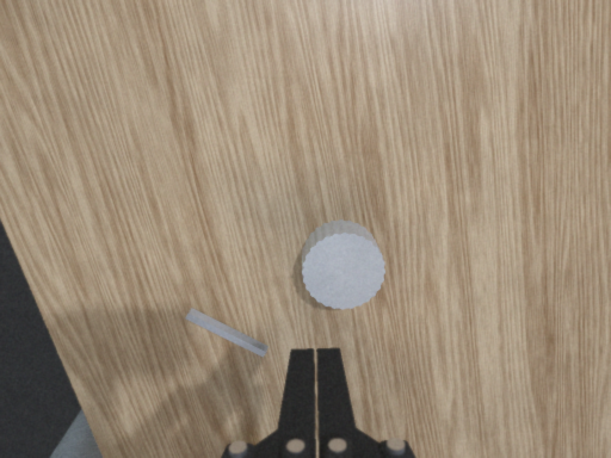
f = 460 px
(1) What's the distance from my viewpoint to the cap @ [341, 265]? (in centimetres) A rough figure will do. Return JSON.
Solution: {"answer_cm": 29}
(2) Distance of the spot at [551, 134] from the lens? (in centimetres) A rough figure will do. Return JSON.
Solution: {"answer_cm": 29}
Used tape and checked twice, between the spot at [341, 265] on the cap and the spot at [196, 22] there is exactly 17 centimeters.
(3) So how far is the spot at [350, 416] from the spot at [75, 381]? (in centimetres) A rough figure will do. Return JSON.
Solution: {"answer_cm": 29}
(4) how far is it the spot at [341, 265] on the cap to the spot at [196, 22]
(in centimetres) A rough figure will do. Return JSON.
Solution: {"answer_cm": 17}
